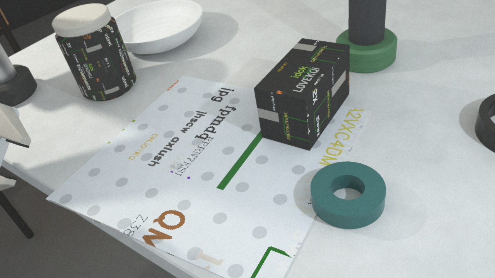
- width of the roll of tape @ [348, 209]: 2.7 inches.
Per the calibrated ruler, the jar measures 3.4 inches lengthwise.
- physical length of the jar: 3.4 inches.
